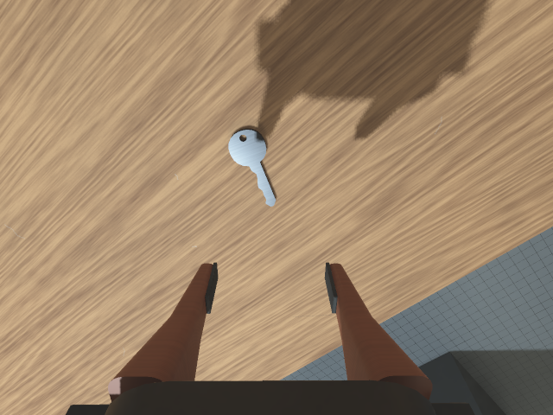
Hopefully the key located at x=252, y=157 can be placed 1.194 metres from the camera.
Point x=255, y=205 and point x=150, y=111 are 0.08 metres apart.
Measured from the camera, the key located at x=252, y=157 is 0.204 metres away.
